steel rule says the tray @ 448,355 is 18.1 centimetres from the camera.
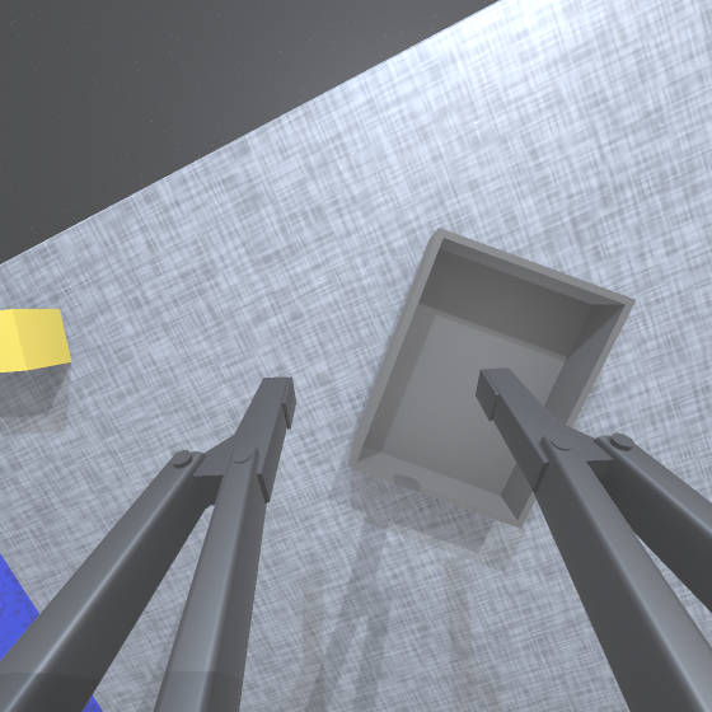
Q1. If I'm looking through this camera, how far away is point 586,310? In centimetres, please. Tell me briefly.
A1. The camera is 17.4 centimetres from point 586,310.

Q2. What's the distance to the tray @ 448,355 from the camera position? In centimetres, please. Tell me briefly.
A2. I'll go with the given 18.1 centimetres.

